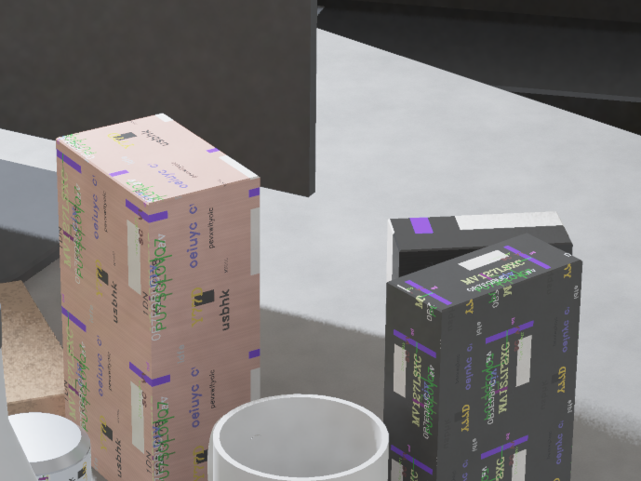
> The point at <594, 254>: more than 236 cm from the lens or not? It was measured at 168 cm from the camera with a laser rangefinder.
no
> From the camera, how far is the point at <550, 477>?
131 cm
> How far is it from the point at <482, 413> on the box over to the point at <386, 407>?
5 cm
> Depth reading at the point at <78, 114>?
163 cm
